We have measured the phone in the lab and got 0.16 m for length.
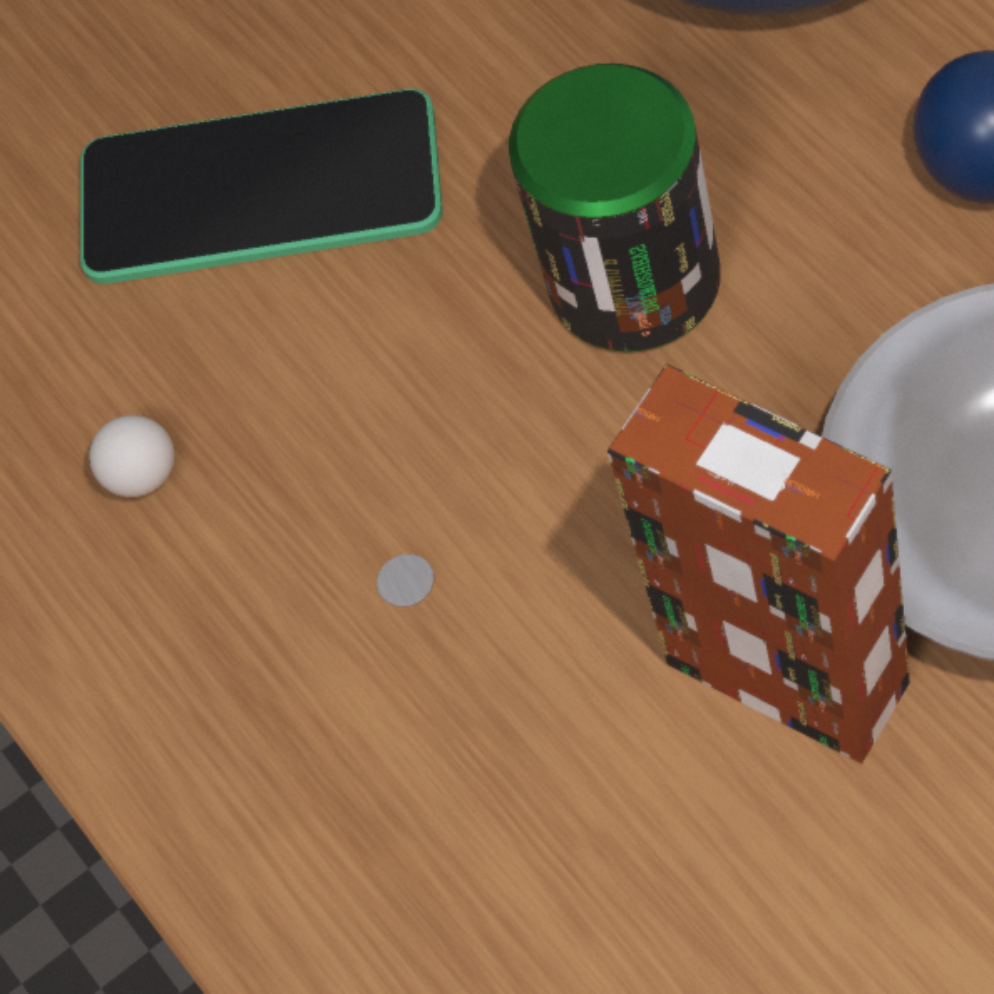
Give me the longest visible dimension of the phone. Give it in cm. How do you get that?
Real size = 16.0 cm (given)
No estimate is needed, so the answer is 16.0 cm.
